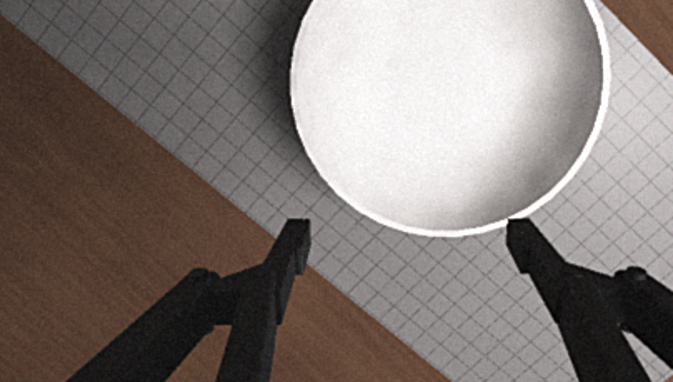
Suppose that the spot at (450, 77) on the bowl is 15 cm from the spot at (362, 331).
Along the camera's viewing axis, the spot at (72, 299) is 32 cm out.
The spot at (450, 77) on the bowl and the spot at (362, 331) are 15 cm apart.
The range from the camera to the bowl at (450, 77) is 25 cm.
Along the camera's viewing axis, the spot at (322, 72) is 24 cm out.
